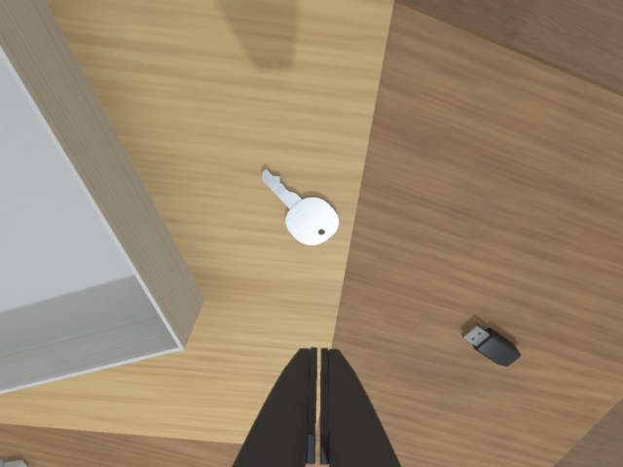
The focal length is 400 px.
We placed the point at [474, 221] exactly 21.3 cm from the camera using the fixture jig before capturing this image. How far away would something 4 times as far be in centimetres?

85.2 cm

